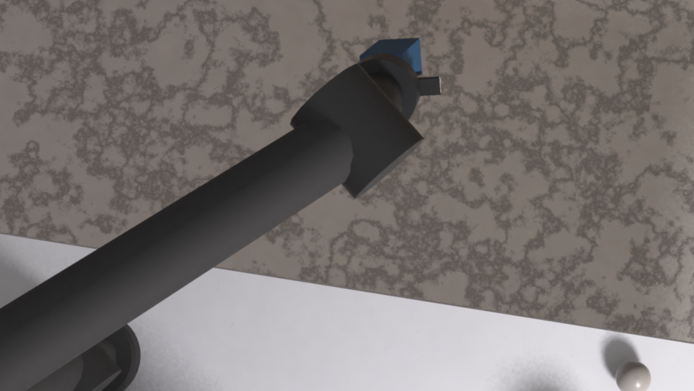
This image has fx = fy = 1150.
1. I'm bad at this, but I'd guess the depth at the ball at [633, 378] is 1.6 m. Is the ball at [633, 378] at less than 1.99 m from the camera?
Yes
